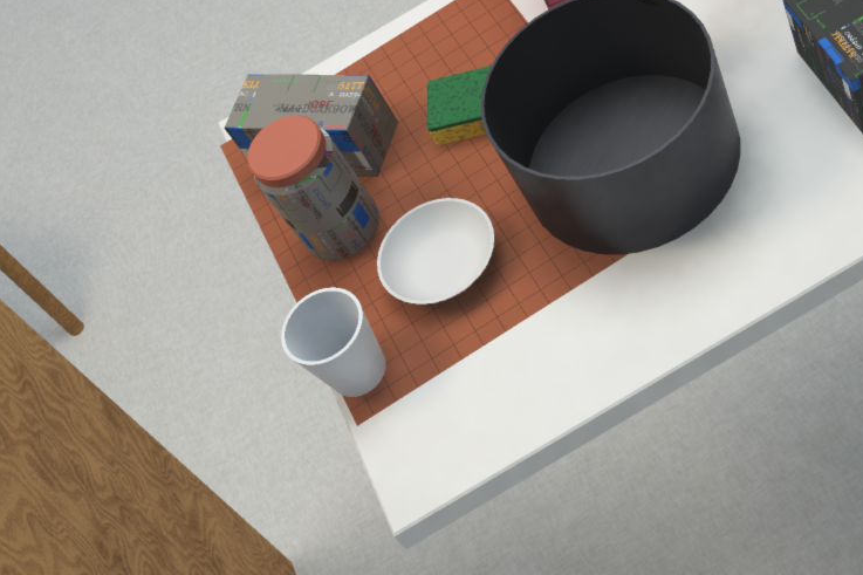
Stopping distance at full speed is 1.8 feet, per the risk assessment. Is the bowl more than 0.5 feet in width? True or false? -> False.
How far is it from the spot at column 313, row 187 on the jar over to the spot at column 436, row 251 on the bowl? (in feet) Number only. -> 0.4
